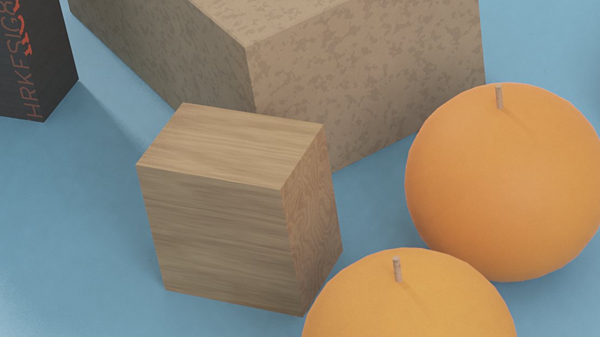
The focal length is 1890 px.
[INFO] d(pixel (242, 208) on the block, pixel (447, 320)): 0.116 m.
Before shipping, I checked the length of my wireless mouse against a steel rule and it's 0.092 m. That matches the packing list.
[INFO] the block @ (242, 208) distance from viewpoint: 0.725 m.
